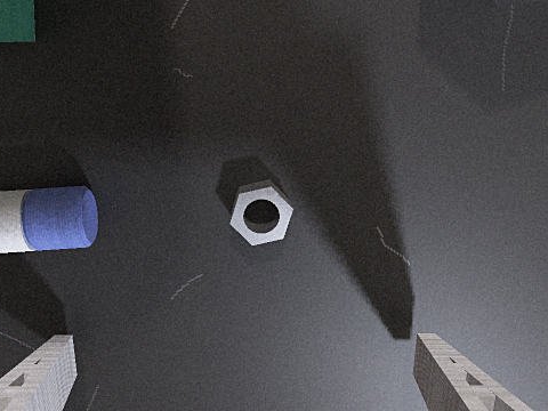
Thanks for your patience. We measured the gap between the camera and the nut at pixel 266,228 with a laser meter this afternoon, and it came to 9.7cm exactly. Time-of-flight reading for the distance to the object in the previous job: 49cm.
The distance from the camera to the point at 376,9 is 9cm.
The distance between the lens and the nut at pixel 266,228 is 9.7cm.
